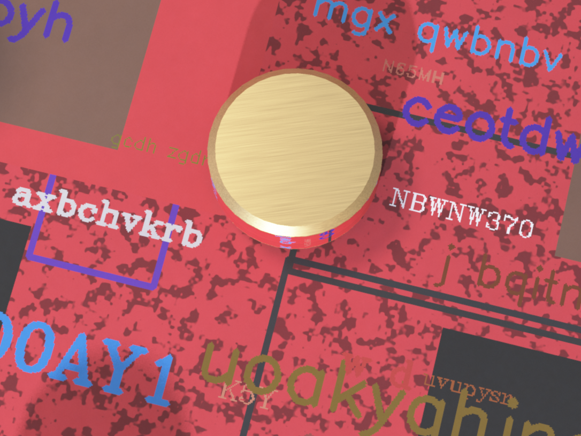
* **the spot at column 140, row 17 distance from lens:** 81.6 cm
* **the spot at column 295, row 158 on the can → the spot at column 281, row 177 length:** 1.2 cm
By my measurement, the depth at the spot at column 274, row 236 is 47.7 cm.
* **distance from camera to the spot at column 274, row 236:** 47.7 cm
